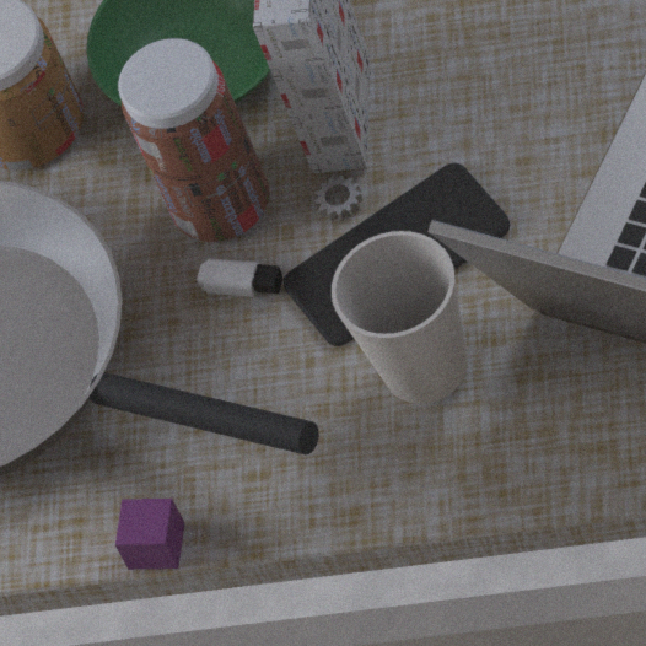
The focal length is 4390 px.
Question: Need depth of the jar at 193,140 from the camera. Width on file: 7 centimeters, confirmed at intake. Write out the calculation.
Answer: True size ~ 7.0 cm, as given
Endpoints: (147, 161), (240, 118)
Size in the image = sqrt((240 - 147)**2 + (161 - 118)**2) = 102 px
Distance from the camera = focal length * true size / size in the image = 4390 * 7.0 / 102 = 301.3 cm
